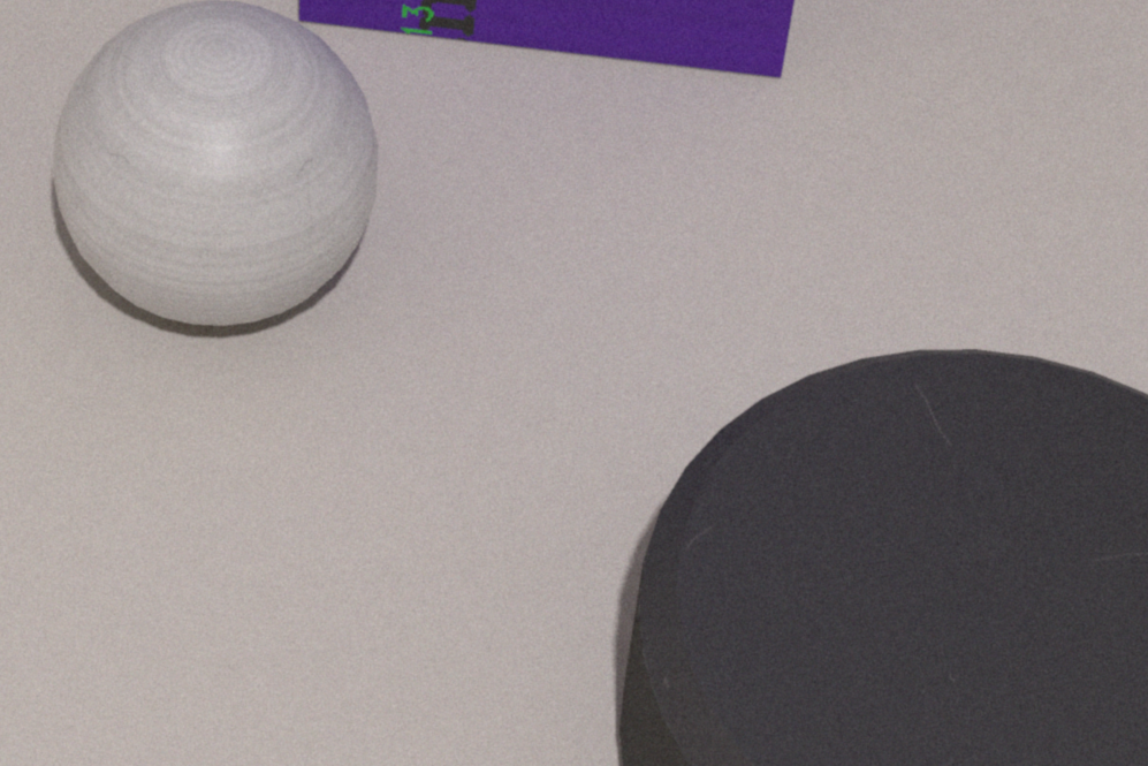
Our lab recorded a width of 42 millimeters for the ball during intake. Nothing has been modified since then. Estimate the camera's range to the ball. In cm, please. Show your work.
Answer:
Physical size = 4.2 cm (from the question)
Edges: (101, 48), (330, 277)
Size in the image = sqrt((330 - 101)^2 + (277 - 48)^2) = 324 px
Focal length ≈ 4060 px
Depth = focal length * physical size / size in the image = 4060 * 4.2 / 324 = 52.6 cm
